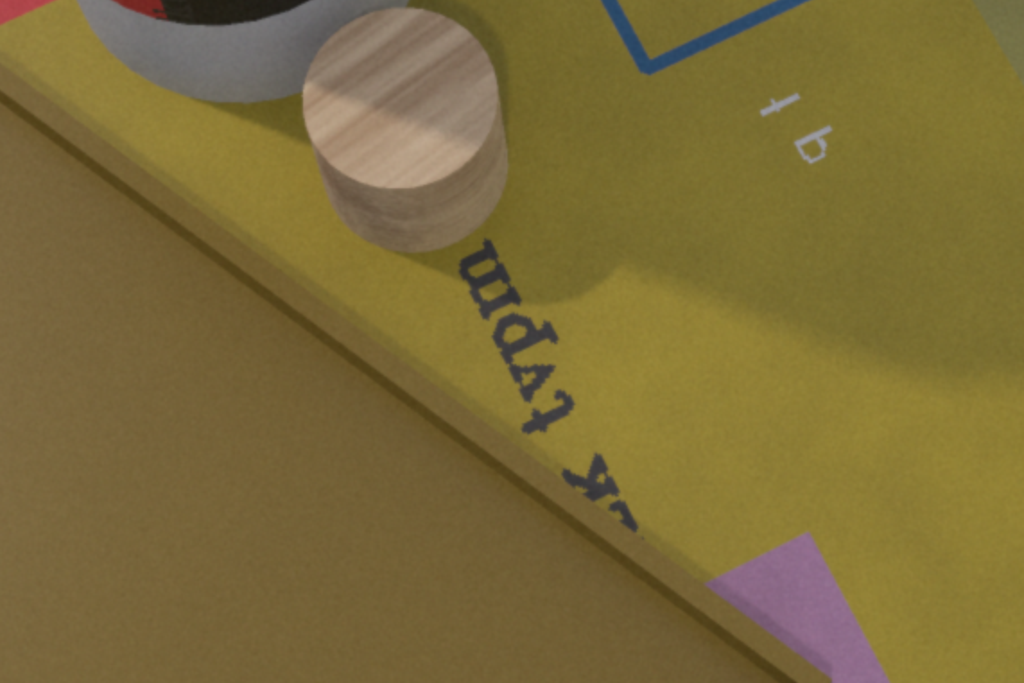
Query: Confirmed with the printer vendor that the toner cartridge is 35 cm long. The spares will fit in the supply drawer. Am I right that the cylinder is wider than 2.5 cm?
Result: yes
